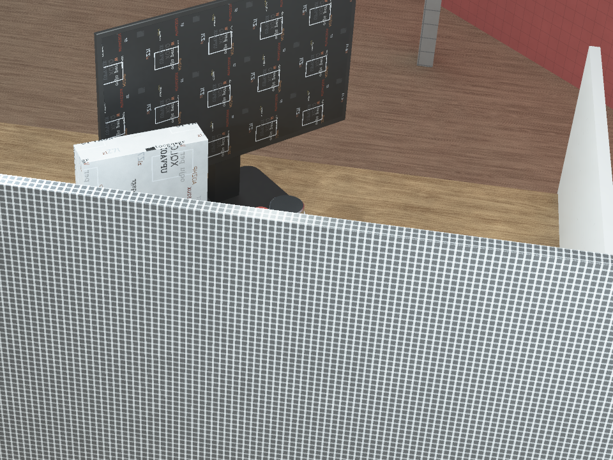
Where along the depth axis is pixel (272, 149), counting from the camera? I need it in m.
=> 4.27 metres.
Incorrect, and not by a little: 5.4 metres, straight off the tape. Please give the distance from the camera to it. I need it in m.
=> 5.4 metres.
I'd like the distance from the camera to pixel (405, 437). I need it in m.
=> 2.07 metres.
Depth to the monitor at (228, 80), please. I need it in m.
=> 2.84 metres.
